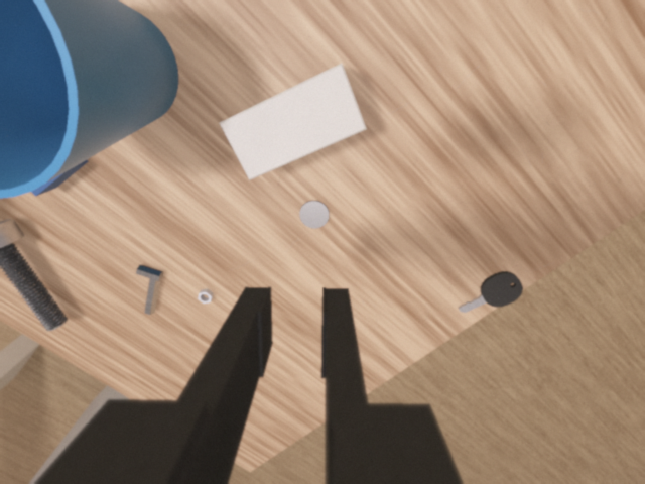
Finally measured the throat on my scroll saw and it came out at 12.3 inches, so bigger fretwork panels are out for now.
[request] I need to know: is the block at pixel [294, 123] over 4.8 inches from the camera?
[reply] yes
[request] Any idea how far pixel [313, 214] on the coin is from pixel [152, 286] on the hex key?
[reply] 5.3 inches
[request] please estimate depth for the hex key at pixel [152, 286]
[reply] 10.4 inches
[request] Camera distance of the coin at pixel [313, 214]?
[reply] 9.4 inches
